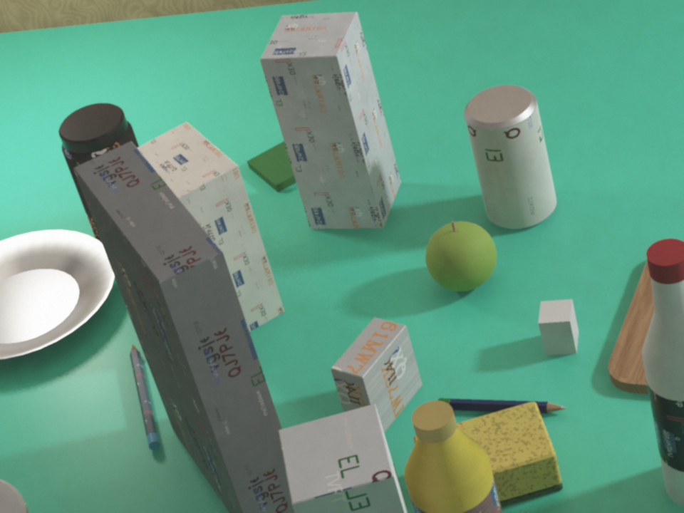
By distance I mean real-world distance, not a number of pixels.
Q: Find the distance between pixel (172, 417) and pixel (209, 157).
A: 0.23 m
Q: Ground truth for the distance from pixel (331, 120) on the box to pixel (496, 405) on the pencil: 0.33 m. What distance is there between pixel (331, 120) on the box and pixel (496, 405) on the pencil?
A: 0.33 m
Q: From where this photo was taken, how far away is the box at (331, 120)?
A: 1.82 m
